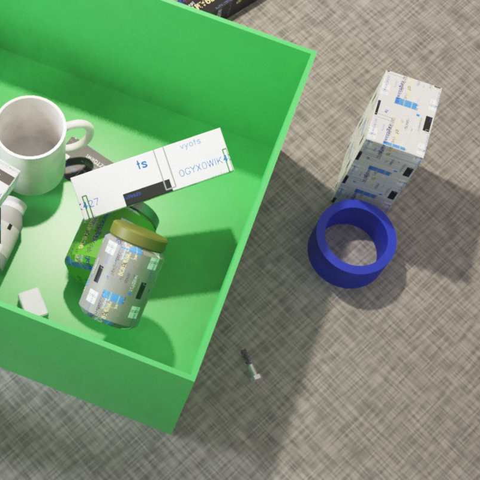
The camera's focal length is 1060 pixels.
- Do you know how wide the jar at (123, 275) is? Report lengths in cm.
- About 7 centimeters.
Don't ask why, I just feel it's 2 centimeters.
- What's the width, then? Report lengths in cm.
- About 7 centimeters.
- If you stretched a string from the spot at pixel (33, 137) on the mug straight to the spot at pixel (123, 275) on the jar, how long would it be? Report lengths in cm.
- About 29 centimeters.
